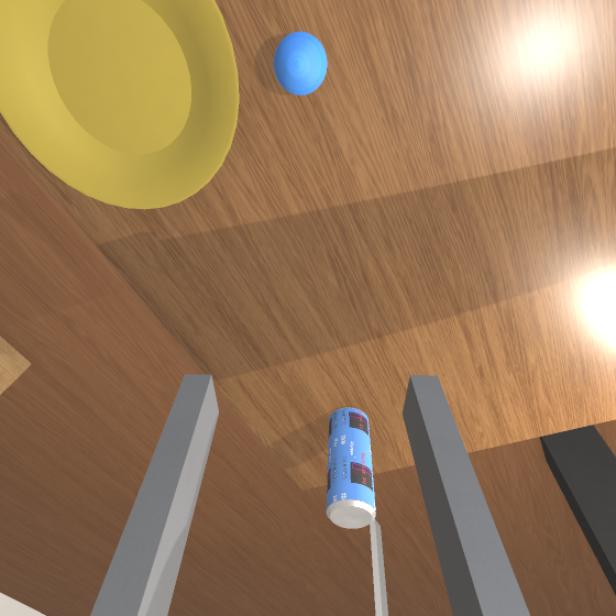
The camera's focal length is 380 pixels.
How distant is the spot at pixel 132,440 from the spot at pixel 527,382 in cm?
Approximately 218.5 centimeters
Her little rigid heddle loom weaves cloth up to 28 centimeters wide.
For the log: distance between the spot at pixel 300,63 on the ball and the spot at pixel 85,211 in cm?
Approximately 25.7 centimeters
